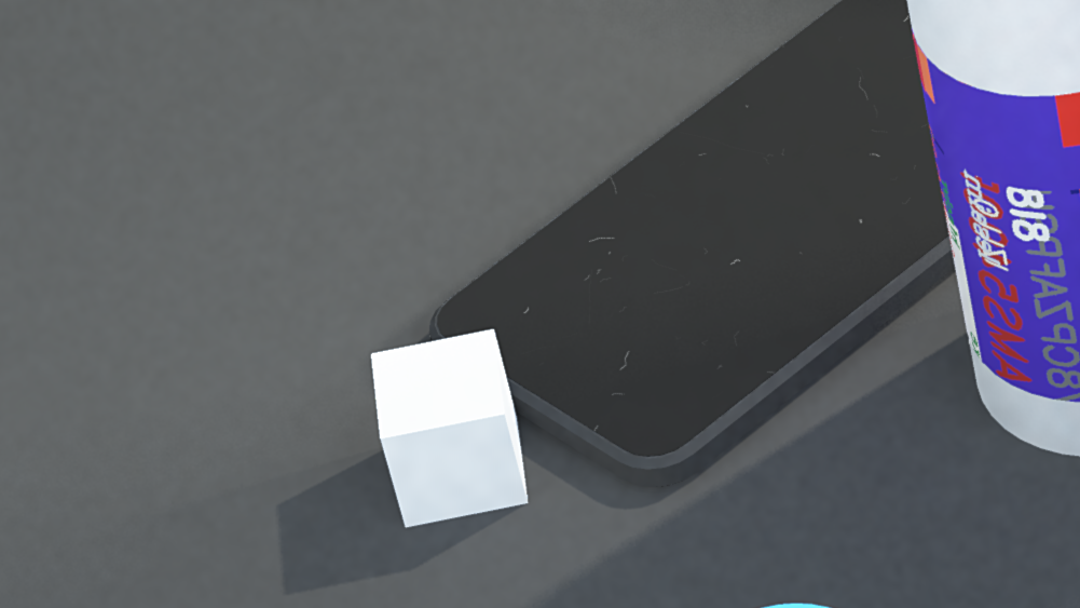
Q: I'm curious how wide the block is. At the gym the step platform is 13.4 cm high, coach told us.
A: about 2.7 cm
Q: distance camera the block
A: about 113.5 cm
